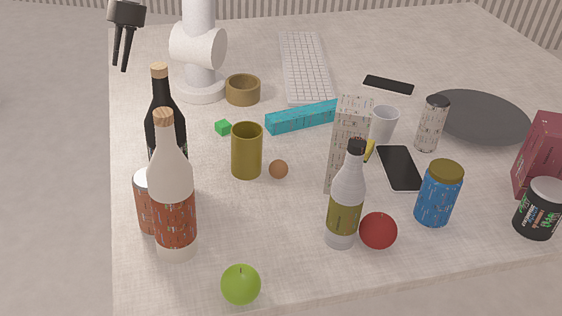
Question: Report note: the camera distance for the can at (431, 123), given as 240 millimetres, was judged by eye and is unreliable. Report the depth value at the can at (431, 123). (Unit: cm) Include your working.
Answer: Real span ≈ 5.1 cm
Endpoints: (419, 119), (442, 126)
Span in pixels = sqrt((442 - 419)^2 + (126 - 119)^2) = 24 px
Focal length ≈ 500 px
Depth = focal length * real span / span in pixels = 500 * 5.1 / 24 = 106.2 cm
